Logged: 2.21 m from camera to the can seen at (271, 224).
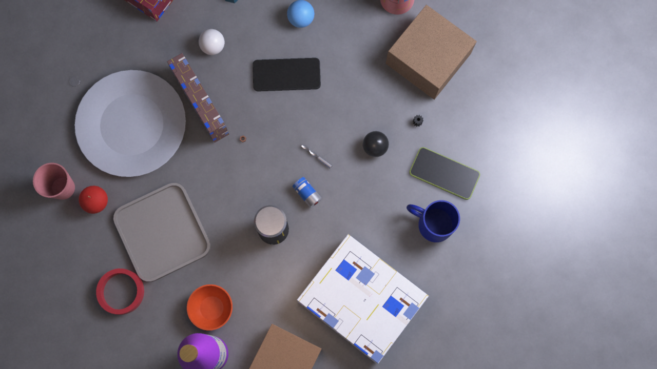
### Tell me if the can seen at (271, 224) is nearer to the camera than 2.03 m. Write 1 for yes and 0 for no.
0

